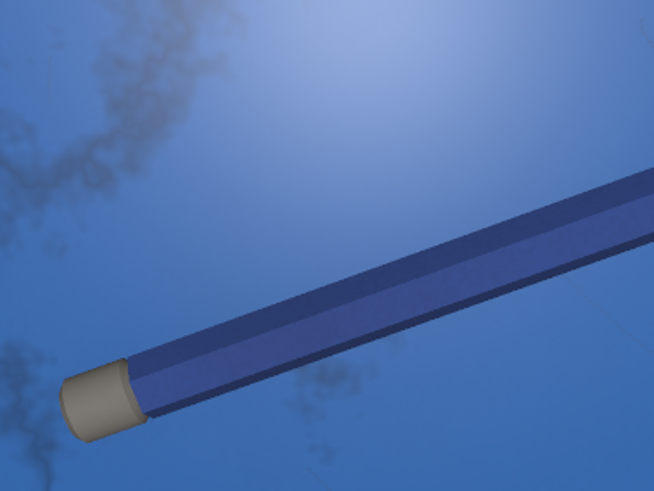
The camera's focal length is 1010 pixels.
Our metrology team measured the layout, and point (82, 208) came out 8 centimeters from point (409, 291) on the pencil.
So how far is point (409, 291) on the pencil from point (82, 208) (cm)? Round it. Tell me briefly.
Straight line: 8 centimeters.
